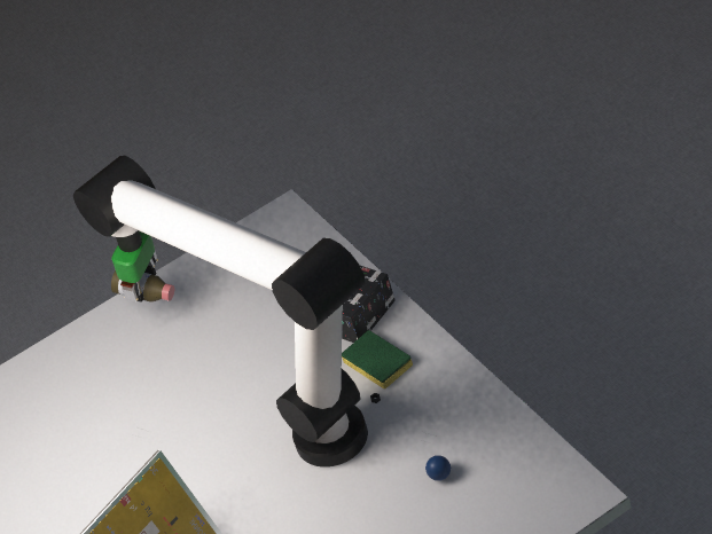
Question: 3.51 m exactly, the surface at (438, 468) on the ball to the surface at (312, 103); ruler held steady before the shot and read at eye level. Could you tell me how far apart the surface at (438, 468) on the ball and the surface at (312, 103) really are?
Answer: 3.51 m

